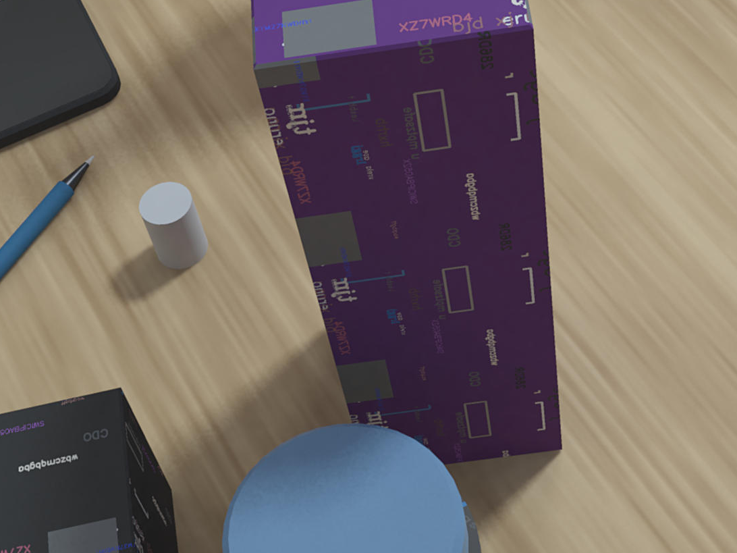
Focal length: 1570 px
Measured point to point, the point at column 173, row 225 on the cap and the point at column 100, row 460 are 12.4cm apart.
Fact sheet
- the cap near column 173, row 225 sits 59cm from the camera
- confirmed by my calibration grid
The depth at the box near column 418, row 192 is 42.4cm.
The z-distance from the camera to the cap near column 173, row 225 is 59cm.
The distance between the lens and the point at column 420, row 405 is 51.3cm.
